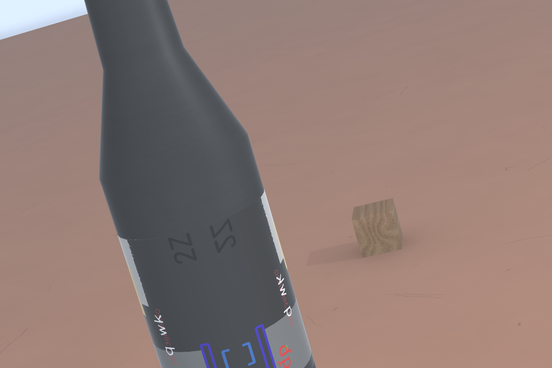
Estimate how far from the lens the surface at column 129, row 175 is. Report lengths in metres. About 0.423 m.
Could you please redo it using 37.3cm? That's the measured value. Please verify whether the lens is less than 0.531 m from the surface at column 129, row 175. Yes.
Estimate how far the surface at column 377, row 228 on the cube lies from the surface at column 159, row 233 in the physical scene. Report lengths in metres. About 0.252 m.
